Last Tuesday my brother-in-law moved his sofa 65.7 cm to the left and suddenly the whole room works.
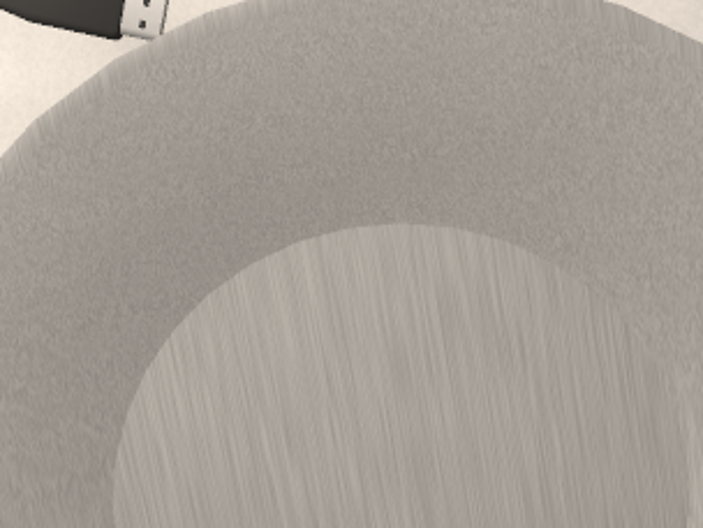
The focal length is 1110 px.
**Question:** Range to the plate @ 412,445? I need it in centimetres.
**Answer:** 19.8 cm

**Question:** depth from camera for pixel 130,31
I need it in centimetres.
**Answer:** 18.7 cm

